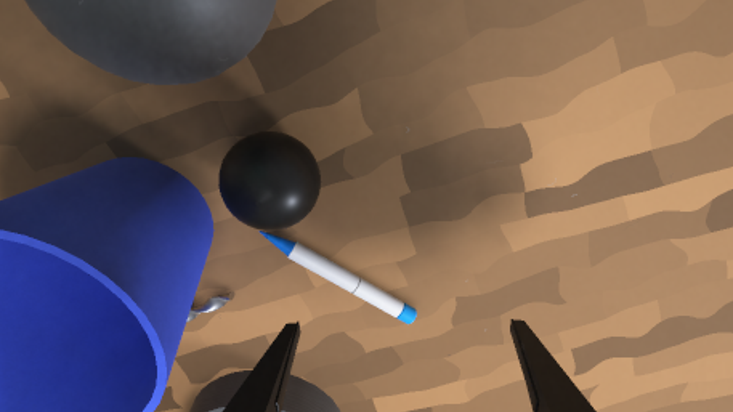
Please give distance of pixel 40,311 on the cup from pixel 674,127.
27.3cm
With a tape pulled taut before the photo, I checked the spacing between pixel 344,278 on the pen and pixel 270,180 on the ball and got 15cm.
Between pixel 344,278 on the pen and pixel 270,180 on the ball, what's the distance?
15cm
